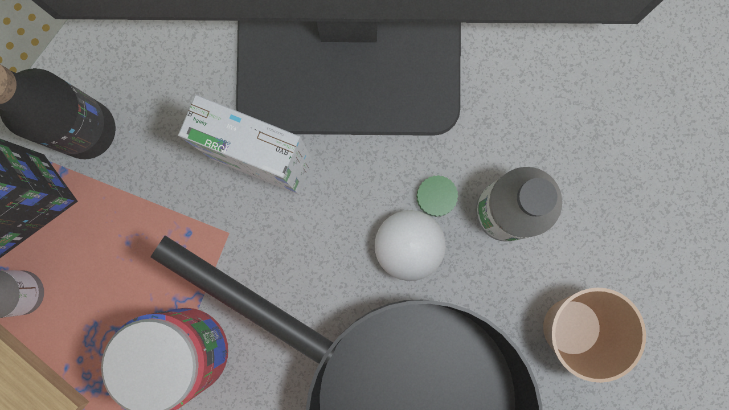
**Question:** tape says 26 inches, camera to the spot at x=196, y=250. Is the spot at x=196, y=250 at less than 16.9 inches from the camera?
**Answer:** Nope.

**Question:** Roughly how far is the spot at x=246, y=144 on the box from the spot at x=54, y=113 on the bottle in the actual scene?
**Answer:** Around 4.8 inches.

